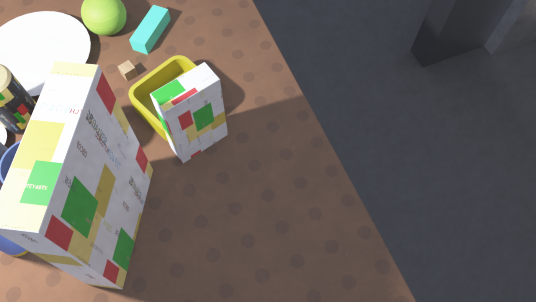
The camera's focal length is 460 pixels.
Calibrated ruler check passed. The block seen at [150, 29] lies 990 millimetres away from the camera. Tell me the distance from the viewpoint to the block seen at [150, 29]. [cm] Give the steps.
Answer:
Distance from the camera ≈ 99.0 cm (from the question)
So the depth is 99.0 cm.
